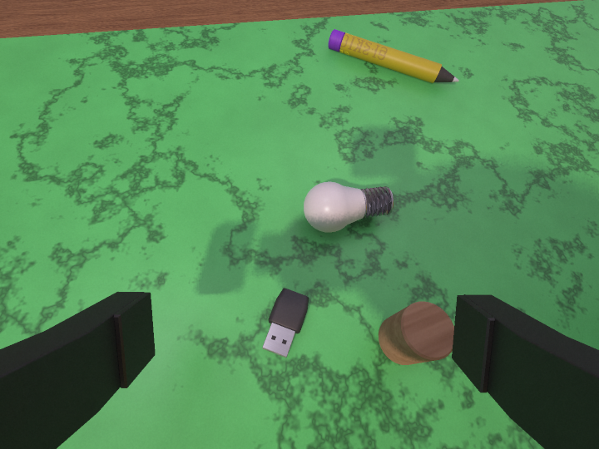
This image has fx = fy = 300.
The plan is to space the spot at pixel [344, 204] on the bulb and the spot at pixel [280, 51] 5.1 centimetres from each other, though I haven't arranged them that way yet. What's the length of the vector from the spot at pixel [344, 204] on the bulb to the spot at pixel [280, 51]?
17.4 centimetres

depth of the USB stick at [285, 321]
14 centimetres

